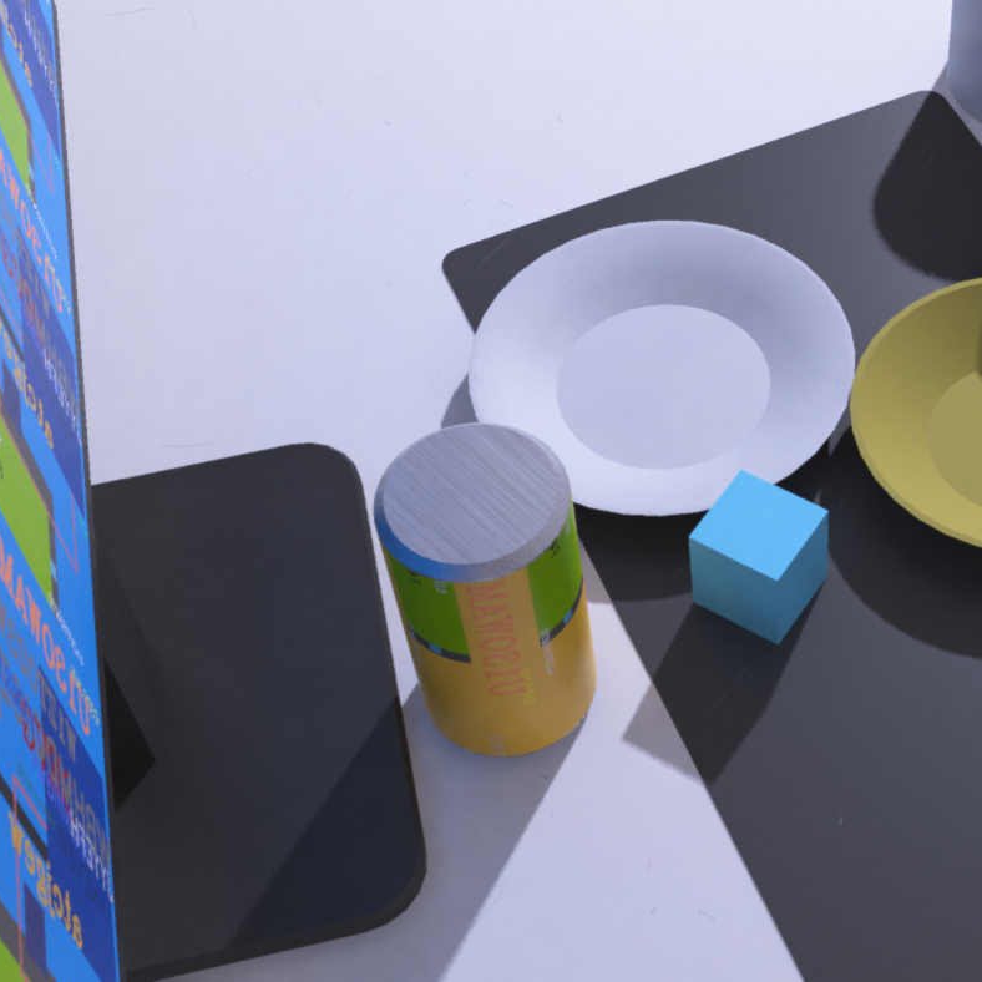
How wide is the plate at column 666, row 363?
158 millimeters
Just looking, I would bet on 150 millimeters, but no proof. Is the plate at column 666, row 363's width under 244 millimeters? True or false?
True
